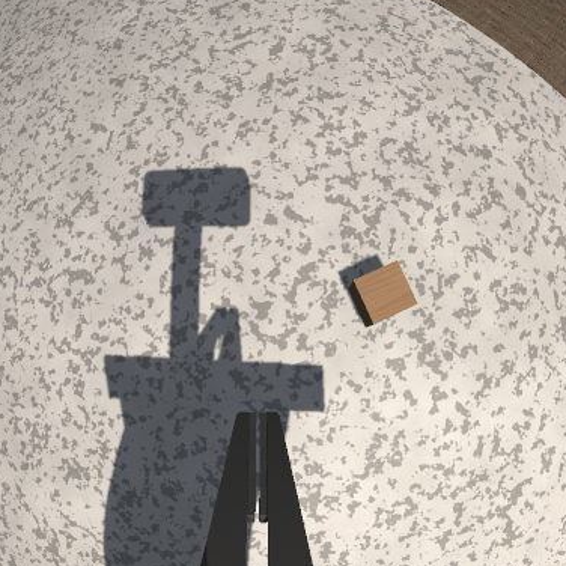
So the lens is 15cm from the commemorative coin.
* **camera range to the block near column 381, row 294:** 22cm.
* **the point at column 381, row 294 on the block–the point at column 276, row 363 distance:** 8.1cm.
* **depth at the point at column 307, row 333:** 25.1cm.
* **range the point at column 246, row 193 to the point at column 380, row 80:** 14.3cm.
